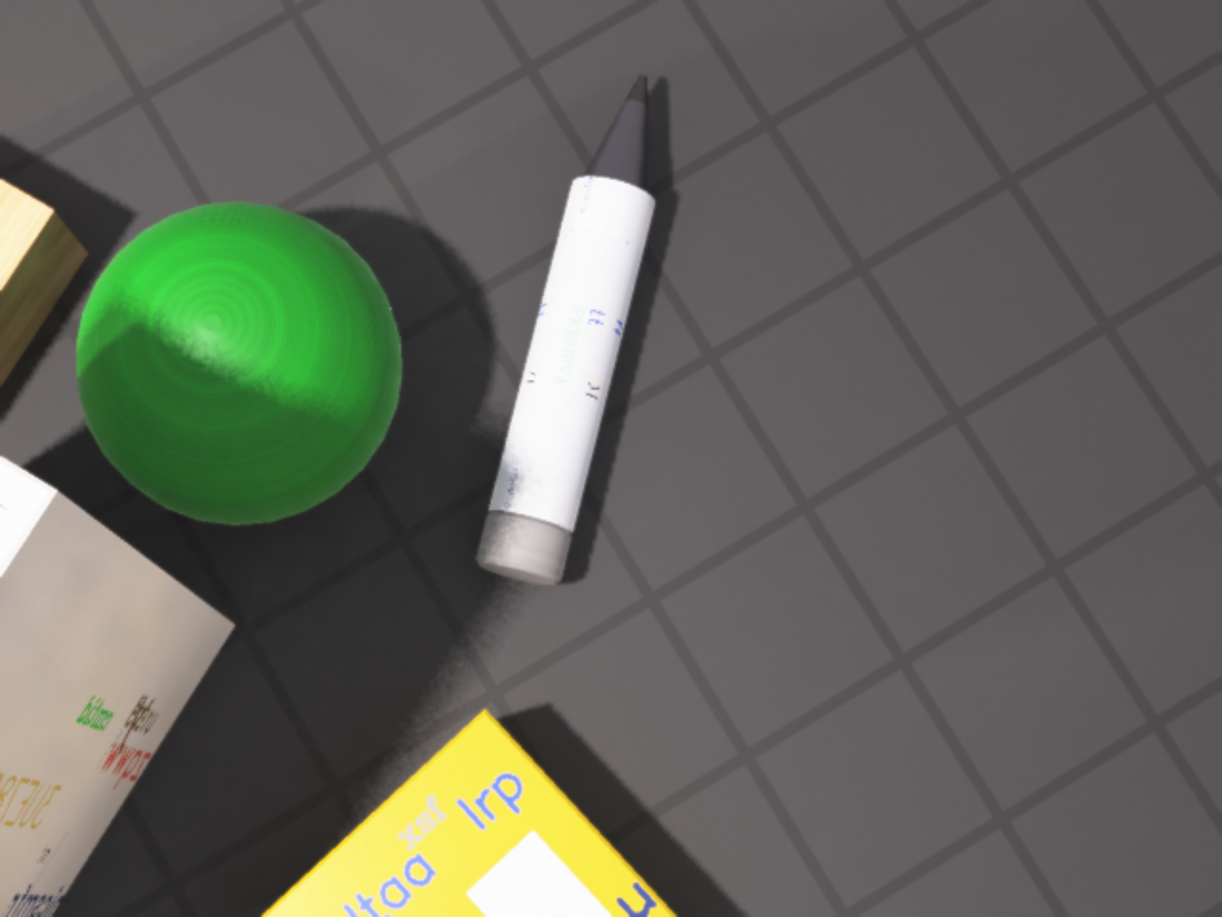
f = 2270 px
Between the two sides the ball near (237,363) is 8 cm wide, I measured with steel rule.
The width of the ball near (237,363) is 8 cm.
